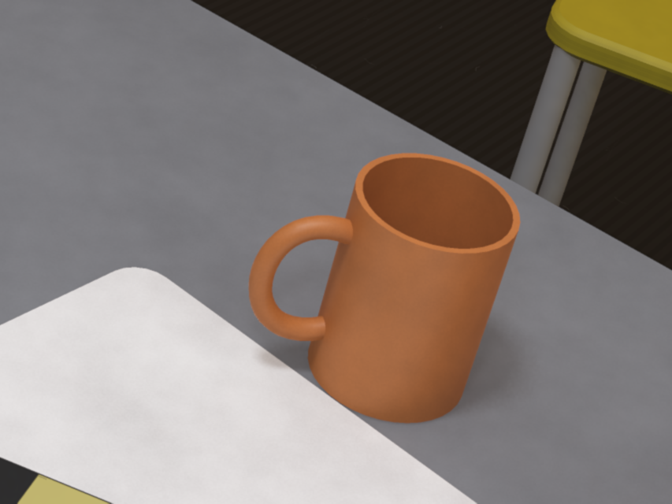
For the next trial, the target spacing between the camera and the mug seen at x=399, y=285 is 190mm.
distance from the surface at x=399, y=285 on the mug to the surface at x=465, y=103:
1880mm.
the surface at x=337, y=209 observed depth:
989mm.
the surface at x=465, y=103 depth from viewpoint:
2692mm.
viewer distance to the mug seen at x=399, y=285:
829mm.
